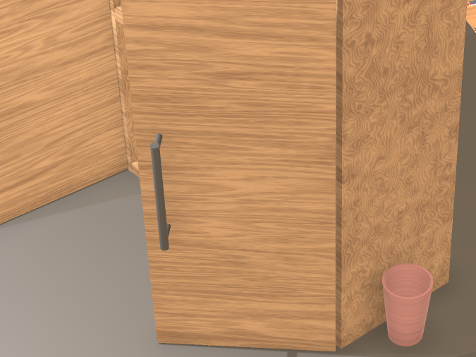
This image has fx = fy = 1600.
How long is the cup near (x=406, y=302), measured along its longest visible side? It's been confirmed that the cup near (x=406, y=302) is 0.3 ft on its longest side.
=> 0.3 ft.
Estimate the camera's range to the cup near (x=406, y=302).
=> Approximately 5.6 ft.
